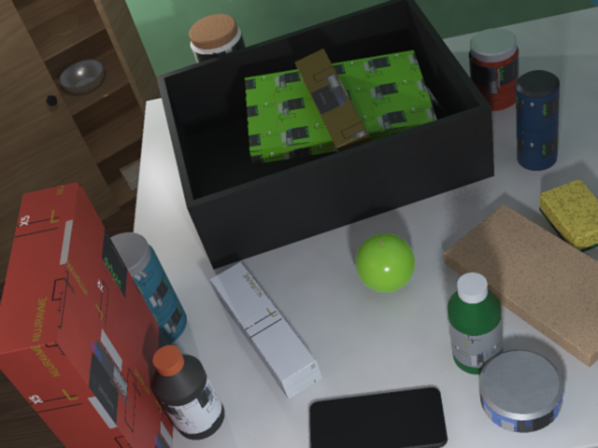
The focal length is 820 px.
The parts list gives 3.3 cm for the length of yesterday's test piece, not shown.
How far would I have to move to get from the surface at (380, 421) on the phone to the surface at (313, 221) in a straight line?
Just about 30.1 cm.
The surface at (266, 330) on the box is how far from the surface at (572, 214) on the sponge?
Just about 39.7 cm.
